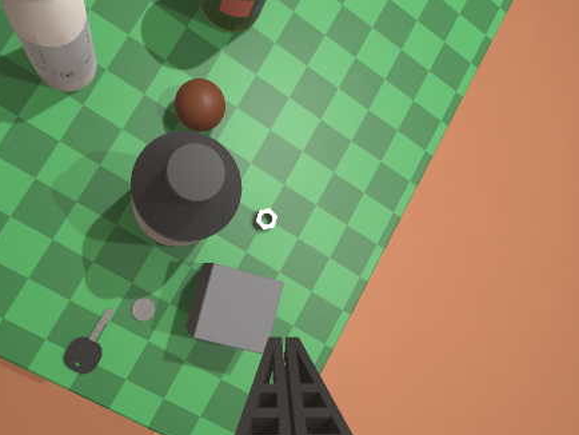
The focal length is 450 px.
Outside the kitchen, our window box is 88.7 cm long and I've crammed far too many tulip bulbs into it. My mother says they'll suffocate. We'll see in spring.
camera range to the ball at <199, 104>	34.1 cm
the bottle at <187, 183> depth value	23.2 cm
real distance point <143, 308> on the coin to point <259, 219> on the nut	11.9 cm
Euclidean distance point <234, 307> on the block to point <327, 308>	11 cm
